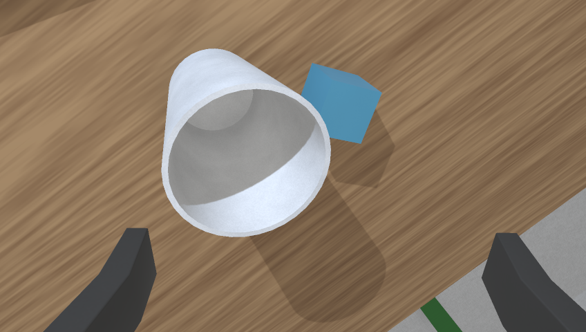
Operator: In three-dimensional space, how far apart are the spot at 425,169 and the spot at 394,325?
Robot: 19.3 cm.
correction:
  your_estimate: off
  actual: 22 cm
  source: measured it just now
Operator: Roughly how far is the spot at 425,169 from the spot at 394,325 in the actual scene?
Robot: 22 cm.
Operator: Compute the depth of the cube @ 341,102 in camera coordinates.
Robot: 36.8 cm.
